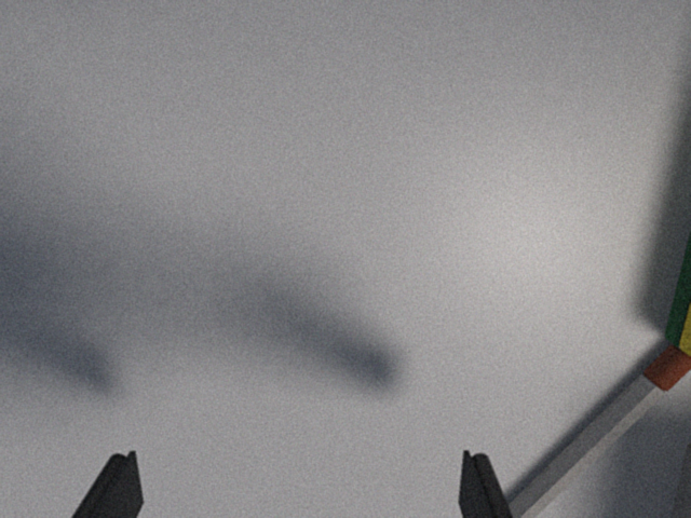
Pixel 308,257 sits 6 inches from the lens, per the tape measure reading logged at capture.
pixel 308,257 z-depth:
6 inches
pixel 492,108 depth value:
6 inches
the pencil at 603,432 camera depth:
7 inches
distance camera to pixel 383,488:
7 inches
